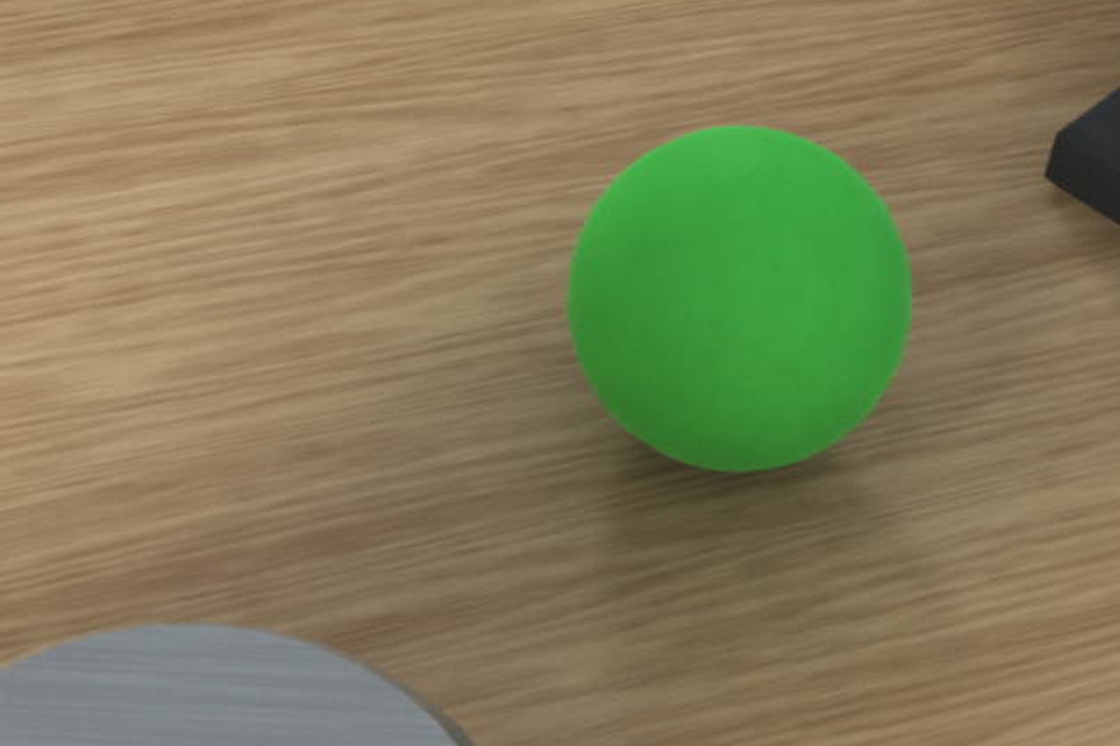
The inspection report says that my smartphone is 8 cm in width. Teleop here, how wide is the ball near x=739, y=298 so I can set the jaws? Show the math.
Depth ~ 41.5 cm
Edge pixels: (568, 299), (910, 299)
Size in pixels = 910 - 568 = 342 px
Focal length ~ 2780 px
True size = depth * size in pixels / focal length = 41.5 * 342 / 2780 = 5.1 cm
